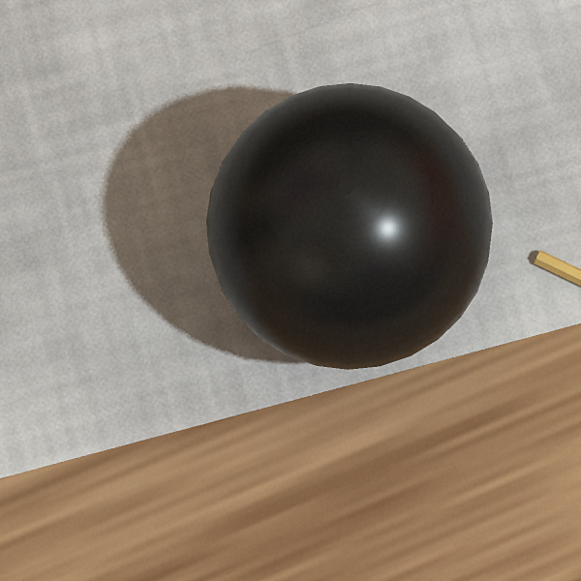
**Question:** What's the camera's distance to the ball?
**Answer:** 537 mm

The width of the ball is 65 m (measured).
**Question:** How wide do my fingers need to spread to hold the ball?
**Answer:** Roughly 65 mm. The 65 m figure must have the wrong number or unit.

